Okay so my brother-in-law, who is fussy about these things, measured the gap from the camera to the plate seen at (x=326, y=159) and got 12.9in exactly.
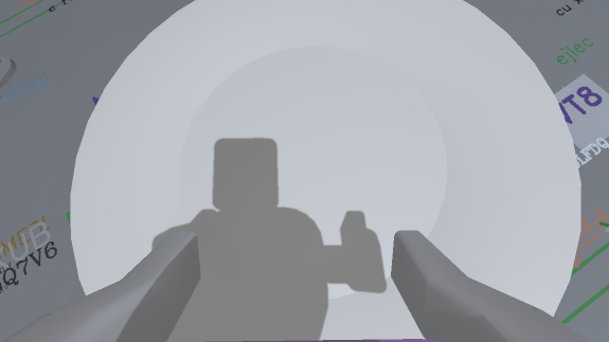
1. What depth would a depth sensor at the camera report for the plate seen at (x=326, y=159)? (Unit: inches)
12.9in
